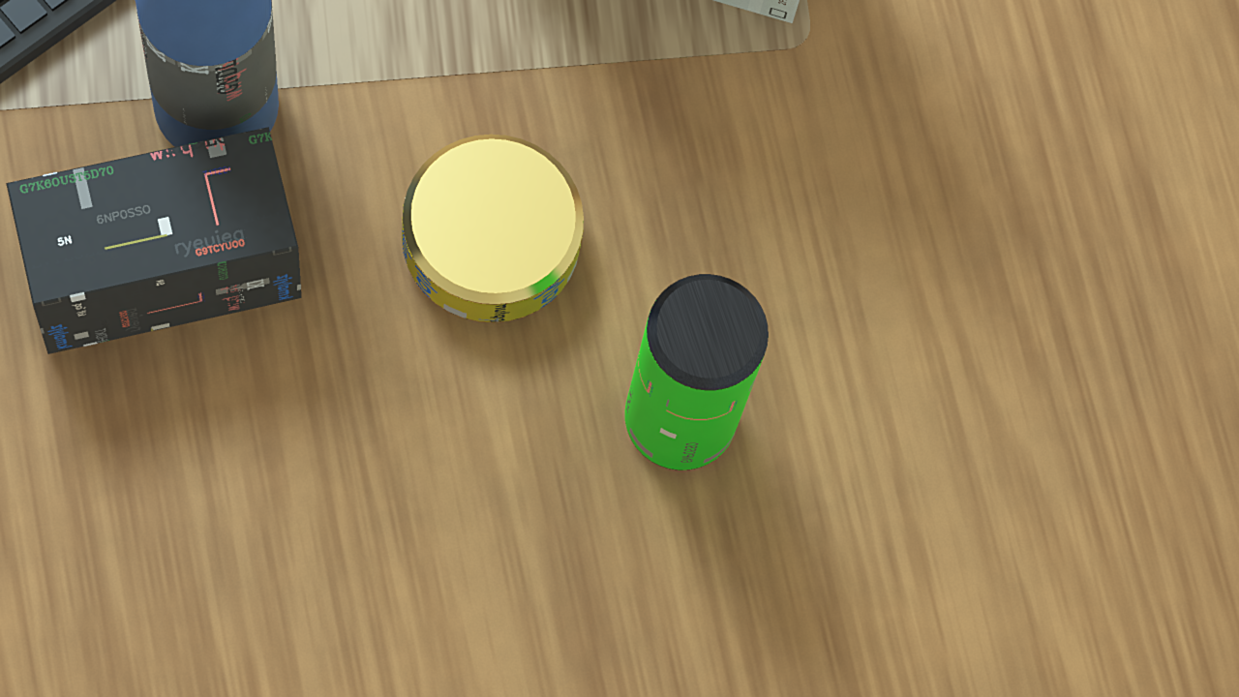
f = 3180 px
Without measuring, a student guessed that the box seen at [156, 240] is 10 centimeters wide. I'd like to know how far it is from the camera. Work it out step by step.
True size ~ 12.0 cm
Edges: (25, 269), (288, 211)
Size in pixels = sqrt((288 - 25)**2 + (269 - 211)**2) = 269 px
Distance from the camera = focal length * true size / size in pixels = 3180 * 12.0 / 269 = 141.9 cm
